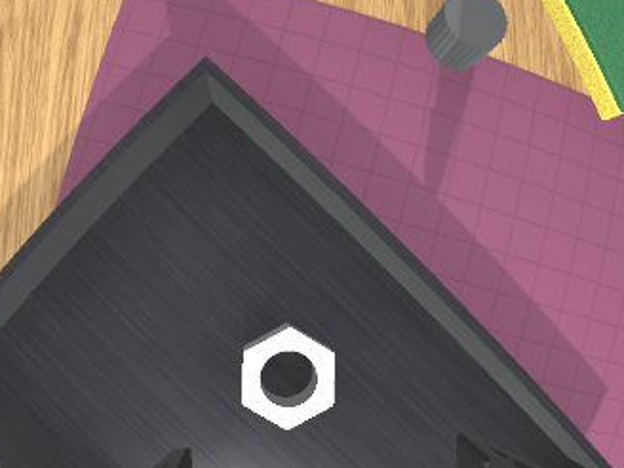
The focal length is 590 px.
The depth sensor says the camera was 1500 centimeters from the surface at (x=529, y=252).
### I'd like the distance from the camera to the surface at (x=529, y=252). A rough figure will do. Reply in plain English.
I think there's been a mix-up: it looks like 28 centimeters, not 1500 centimeters.

